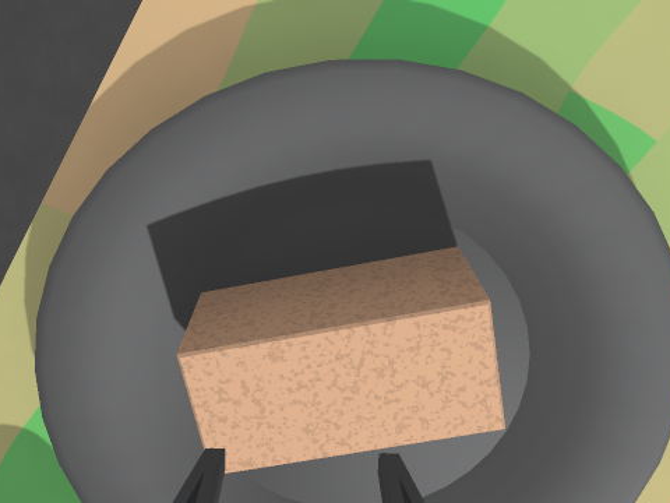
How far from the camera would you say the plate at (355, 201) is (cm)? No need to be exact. 21
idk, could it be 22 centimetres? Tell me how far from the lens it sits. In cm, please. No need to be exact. 21
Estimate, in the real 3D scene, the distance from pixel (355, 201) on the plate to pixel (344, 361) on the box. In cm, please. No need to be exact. 5
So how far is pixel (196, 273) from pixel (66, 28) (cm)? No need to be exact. 95
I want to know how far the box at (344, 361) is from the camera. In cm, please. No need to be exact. 18
